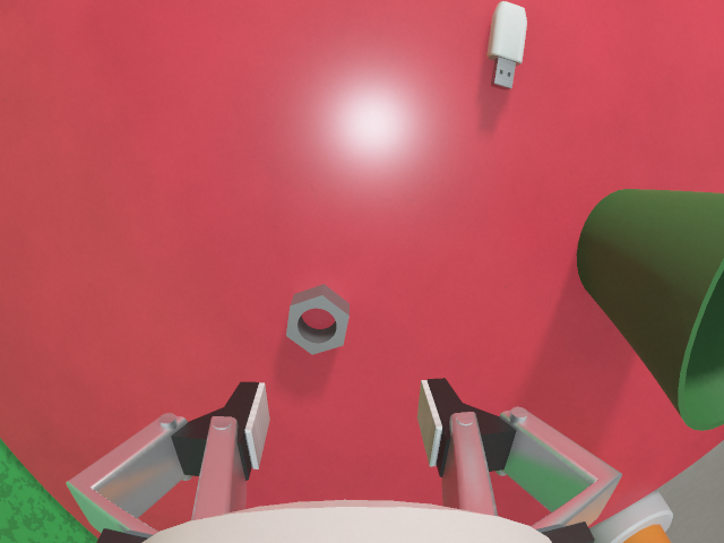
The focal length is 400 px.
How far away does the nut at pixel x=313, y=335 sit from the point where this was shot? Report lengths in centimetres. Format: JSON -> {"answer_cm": 17.8}
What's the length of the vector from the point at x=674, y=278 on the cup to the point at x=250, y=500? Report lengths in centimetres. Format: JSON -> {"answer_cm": 26.3}
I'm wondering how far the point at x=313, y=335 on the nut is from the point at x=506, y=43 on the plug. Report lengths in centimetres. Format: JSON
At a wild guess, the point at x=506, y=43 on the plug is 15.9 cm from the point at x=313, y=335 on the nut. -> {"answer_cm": 15.2}
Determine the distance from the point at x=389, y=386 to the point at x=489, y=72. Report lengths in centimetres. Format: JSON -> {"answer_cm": 15.6}
